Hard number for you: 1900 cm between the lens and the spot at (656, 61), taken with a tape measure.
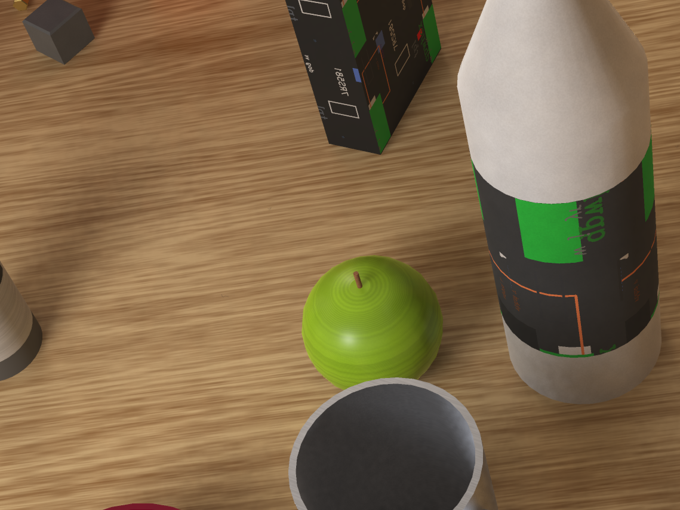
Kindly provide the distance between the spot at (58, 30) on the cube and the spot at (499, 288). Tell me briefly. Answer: Close to 39 cm.
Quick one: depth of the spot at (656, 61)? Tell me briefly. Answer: Roughly 81.7 cm. The 1900 cm figure must have the wrong number or unit.
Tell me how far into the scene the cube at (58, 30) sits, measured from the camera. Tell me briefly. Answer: Roughly 90.4 cm from the viewpoint.
